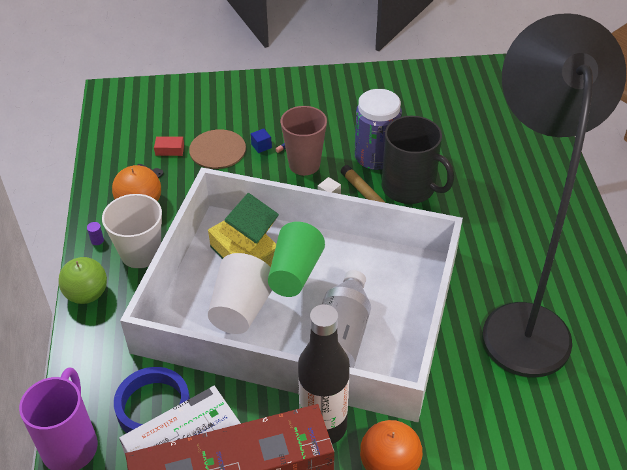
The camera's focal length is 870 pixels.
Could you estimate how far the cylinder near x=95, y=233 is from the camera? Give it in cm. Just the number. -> 130.6
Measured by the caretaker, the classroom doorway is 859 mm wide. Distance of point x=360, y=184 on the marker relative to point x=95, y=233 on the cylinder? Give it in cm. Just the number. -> 41.5
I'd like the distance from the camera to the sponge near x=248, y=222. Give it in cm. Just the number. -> 125.4
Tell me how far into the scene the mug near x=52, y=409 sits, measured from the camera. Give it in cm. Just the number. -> 108.2
